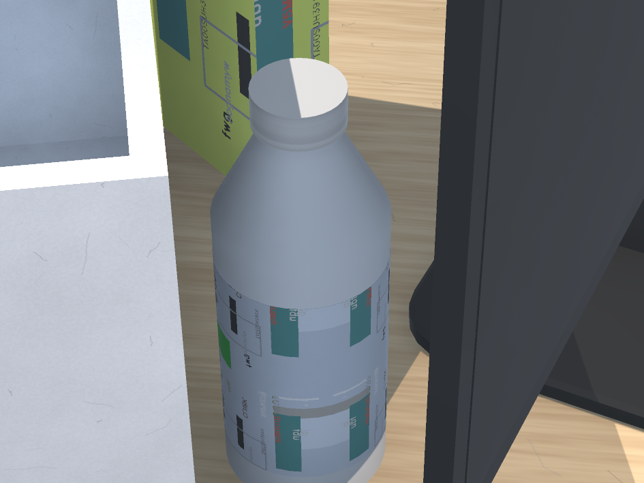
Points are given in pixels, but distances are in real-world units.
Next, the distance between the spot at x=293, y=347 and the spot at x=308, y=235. 0.044 metres
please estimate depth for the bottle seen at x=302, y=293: 0.541 metres
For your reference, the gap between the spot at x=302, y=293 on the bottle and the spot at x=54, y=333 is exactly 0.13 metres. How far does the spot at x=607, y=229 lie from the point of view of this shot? 0.544 metres
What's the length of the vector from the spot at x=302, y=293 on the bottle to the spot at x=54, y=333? 0.13 metres
